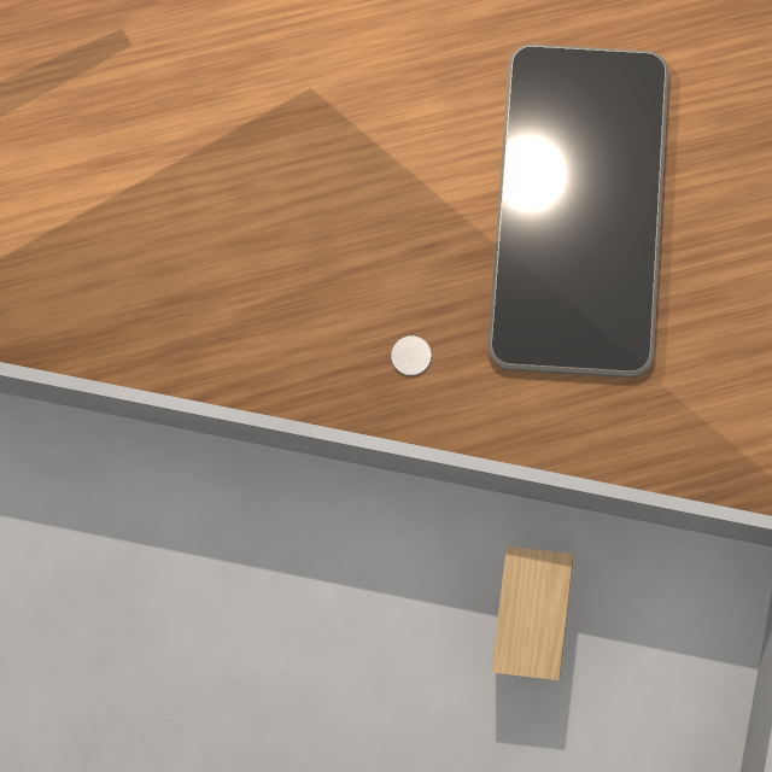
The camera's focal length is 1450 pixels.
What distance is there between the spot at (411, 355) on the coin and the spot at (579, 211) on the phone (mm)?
100
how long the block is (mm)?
52
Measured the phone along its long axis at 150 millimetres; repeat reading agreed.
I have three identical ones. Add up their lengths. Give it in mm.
450
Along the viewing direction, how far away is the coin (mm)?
637
